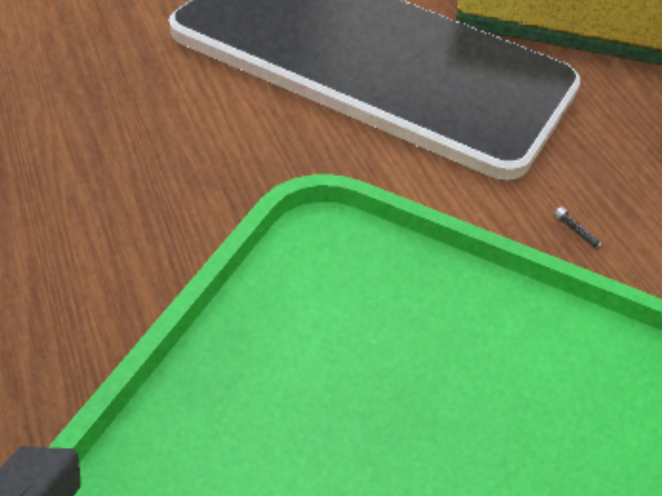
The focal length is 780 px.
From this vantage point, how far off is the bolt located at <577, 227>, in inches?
9.6

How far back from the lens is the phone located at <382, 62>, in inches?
11.4

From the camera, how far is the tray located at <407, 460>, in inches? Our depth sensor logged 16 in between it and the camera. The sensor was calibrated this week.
16

